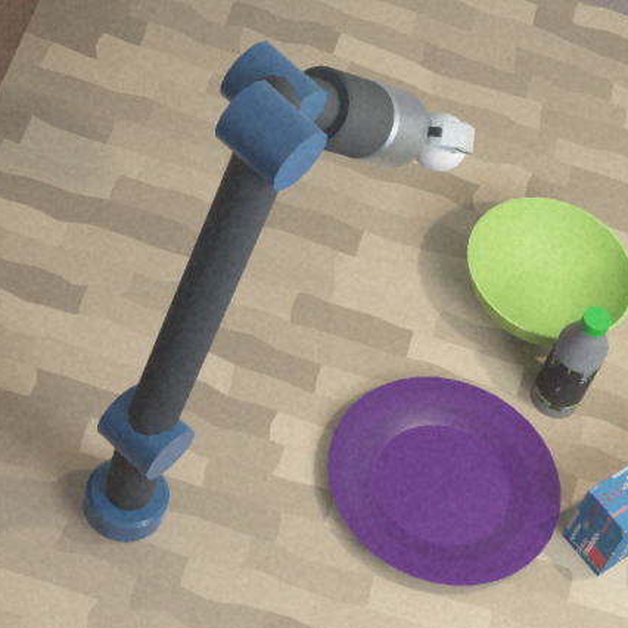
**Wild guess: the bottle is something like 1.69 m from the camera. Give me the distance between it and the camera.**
2.26 m

